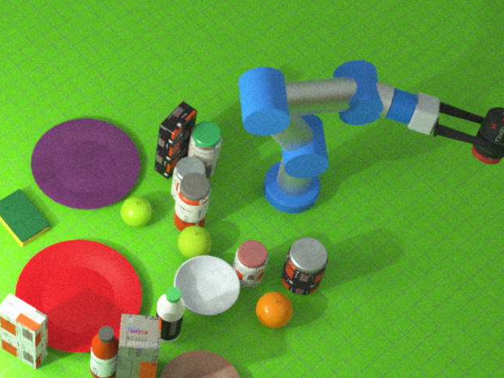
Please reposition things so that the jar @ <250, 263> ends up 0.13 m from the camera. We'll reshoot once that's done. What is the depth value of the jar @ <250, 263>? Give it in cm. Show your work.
Actual size: about 6.5 cm
Edges: (235, 260), (265, 267)
Size in the image = sqrt((265 - 235)^2 + (267 - 260)^2) = 31 px
Focal length: about 1260 px
Depth = focal length * actual size / size in the image = 1260 * 6.5 / 31 = 264.2 cm
